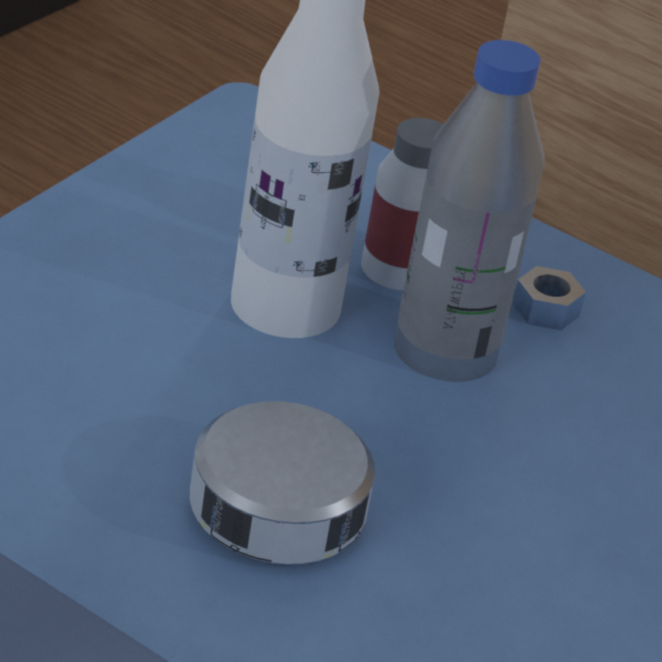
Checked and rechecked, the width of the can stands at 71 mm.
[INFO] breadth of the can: 71 mm
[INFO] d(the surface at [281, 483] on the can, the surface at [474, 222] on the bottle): 147 mm
